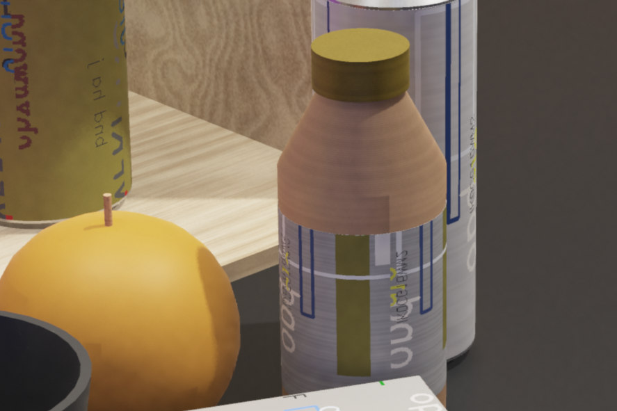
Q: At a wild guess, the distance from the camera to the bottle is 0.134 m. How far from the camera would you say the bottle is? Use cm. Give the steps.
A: Actual size ≈ 11.0 cm
Edges: (361, 28), (361, 384)
Size in pixels = 384 - 28 = 356 px
Focal length ≈ 3070 px
Depth = focal length × actual size / size in pixels = 3070 × 11.0 / 356 = 94.9 cm
